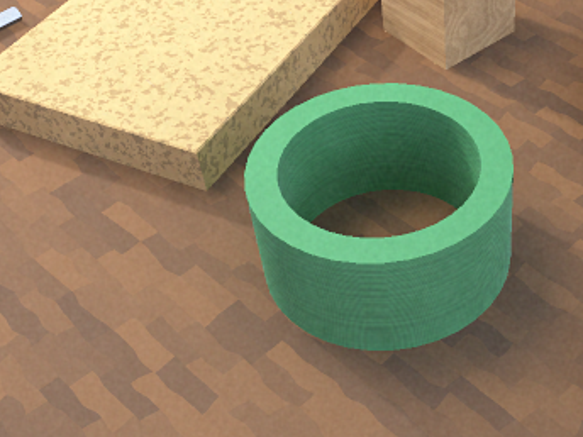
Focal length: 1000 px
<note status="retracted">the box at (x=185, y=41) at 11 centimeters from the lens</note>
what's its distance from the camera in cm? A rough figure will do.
49

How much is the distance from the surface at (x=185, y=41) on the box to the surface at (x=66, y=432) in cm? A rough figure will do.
20

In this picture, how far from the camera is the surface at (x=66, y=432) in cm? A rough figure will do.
36

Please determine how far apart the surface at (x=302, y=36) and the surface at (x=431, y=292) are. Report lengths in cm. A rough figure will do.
18

